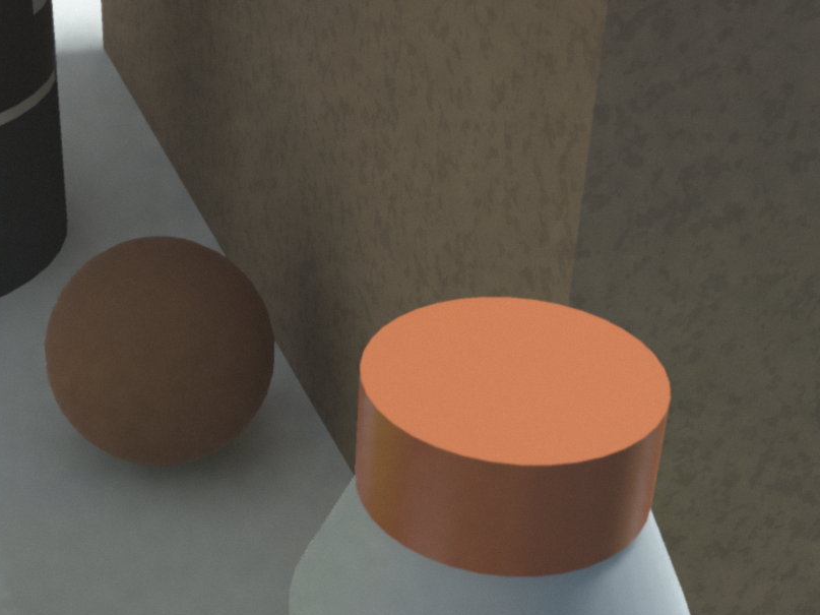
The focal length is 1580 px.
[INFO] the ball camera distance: 27.4 cm
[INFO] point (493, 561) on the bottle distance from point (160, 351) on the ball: 13.5 cm
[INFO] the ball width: 4.1 cm
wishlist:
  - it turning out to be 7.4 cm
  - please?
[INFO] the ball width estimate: 4.1 cm
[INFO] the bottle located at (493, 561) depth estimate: 14.8 cm
